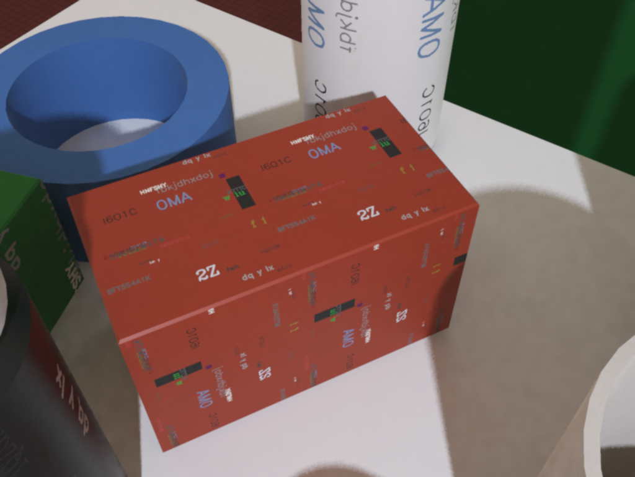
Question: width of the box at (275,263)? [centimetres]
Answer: I'd put it at 11.7 cm.

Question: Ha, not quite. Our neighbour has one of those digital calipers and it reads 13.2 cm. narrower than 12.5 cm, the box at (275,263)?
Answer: No

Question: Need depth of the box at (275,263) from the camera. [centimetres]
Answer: The depth is 23.8 cm.

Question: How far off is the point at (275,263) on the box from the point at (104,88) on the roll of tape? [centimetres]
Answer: 20.8 cm

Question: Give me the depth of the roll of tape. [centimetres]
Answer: 39.3 cm.

